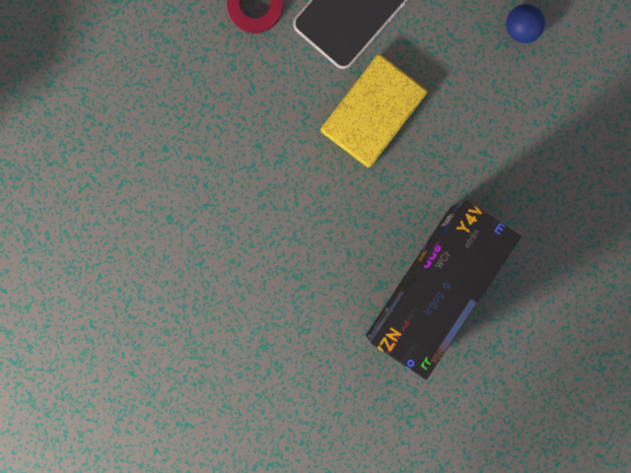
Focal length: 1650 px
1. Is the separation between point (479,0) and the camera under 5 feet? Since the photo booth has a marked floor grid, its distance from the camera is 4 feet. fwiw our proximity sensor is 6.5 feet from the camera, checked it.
yep
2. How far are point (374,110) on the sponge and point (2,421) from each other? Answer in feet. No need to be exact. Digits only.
1
